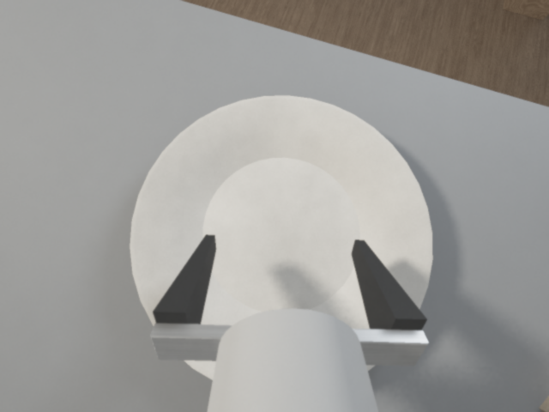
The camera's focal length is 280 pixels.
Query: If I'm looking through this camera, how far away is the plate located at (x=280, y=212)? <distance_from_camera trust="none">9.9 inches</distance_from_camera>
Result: 7.8 inches.
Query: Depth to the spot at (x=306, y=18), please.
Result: 51 inches.
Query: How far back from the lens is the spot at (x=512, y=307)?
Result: 7.5 inches.
